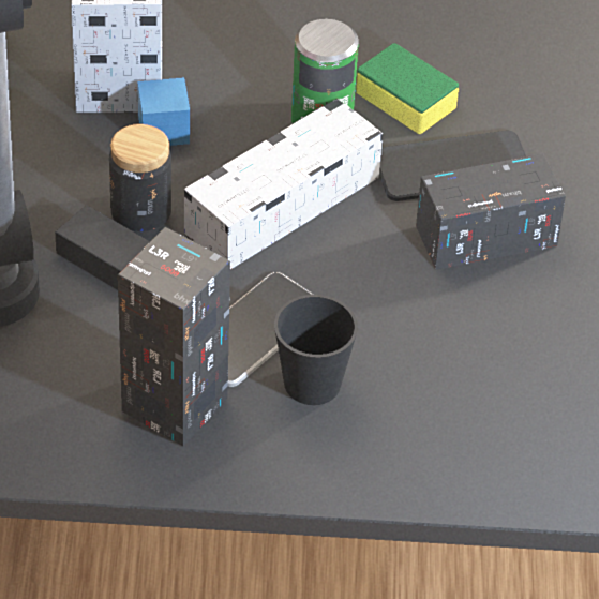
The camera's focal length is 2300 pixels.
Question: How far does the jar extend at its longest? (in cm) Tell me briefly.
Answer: around 11cm

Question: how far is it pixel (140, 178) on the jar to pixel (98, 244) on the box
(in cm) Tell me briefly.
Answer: It's about 8cm.

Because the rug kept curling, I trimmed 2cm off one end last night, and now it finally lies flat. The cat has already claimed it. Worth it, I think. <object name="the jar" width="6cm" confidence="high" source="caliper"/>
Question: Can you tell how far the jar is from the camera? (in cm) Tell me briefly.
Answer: Depth: 225cm.

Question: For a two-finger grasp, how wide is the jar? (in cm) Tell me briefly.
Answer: 6cm

